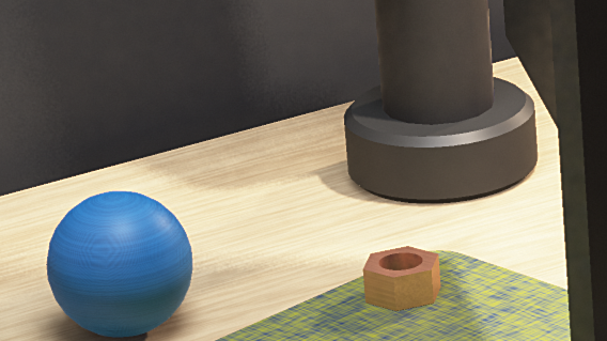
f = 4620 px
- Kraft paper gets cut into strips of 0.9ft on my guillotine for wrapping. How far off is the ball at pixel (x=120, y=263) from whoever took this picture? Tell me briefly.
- About 6.8ft.
